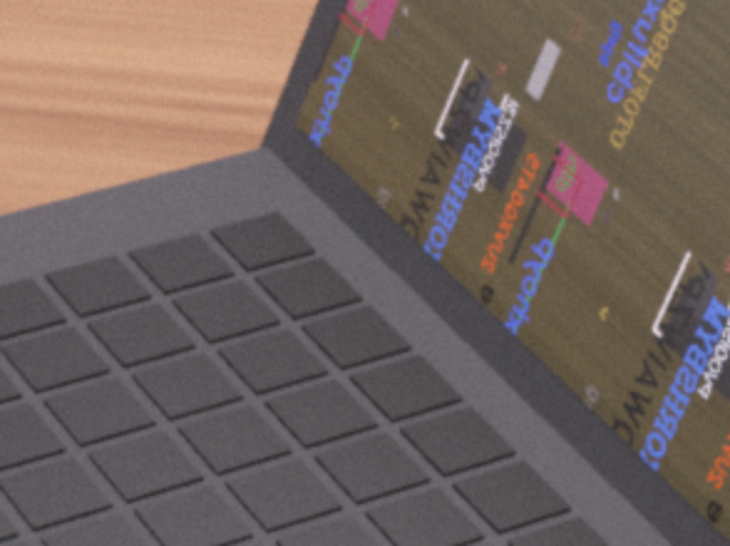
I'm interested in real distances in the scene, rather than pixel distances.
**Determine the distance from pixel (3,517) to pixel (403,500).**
Approximately 7.4 cm

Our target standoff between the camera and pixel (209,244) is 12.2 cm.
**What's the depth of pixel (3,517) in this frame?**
Approximately 60.8 cm

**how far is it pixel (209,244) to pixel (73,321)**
Approximately 4 cm

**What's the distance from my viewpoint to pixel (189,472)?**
Approximately 62.2 cm

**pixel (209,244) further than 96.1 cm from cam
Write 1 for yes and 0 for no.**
0

